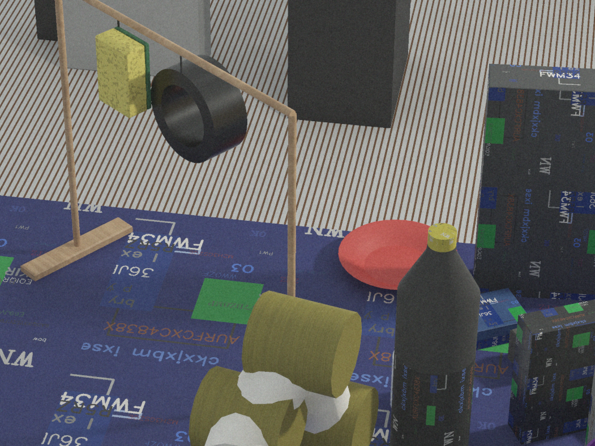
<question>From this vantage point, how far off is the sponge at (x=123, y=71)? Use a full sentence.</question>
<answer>The z-distance from the camera to the sponge at (x=123, y=71) is 2.07 meters.</answer>
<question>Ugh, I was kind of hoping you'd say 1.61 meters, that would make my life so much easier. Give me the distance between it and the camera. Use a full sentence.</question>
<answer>The camera sees the sponge at (x=123, y=71) at a depth of 2.07 meters.</answer>
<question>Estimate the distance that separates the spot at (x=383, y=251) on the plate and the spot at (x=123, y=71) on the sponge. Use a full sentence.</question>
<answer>The segment joining the spot at (x=383, y=251) on the plate and the spot at (x=123, y=71) on the sponge has a length of 0.49 meters.</answer>
